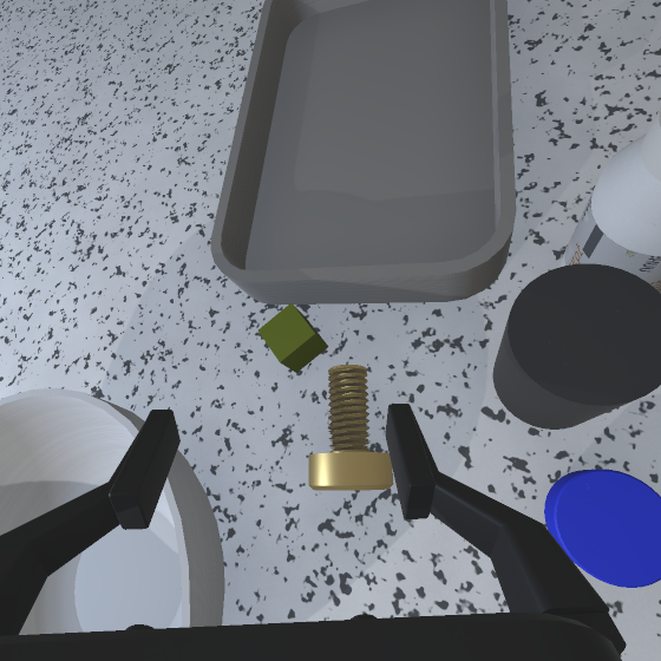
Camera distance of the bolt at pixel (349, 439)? About 18.3 cm
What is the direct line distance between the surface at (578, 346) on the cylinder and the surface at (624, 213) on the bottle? About 4.9 cm
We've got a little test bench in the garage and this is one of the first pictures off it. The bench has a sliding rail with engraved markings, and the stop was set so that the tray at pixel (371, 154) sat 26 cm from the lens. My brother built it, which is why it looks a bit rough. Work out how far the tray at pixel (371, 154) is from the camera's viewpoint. 26 cm
